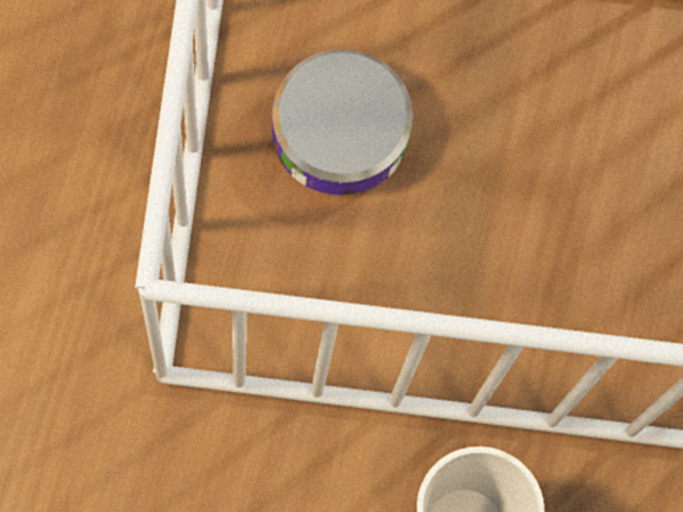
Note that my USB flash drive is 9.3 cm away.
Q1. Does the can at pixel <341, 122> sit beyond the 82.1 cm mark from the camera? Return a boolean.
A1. True

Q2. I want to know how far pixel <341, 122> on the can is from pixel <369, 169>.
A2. 3.4 cm.

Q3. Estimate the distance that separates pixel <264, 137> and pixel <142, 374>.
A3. 16.8 cm.

